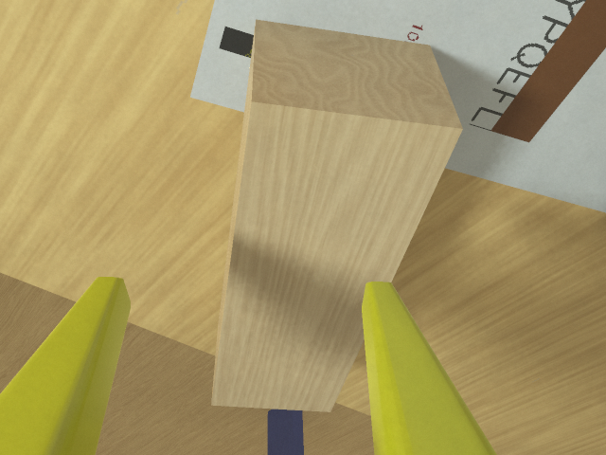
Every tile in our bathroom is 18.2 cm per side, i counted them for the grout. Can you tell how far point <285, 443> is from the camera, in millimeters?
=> about 1899 mm
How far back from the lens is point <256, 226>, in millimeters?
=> about 153 mm
